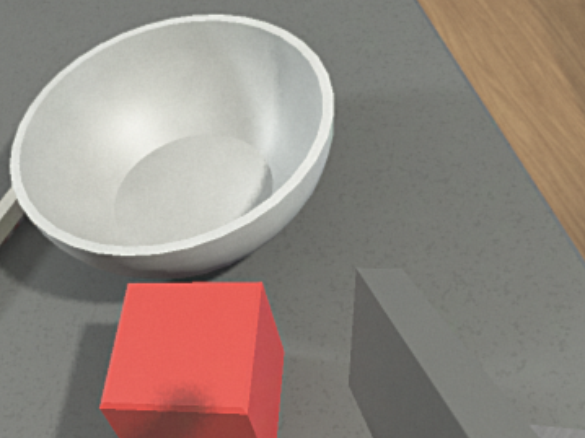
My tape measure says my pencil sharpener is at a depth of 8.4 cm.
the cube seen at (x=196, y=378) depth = 21.2 cm
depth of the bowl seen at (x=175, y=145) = 30.9 cm
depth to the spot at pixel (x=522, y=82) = 132.4 cm
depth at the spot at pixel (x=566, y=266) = 26 cm
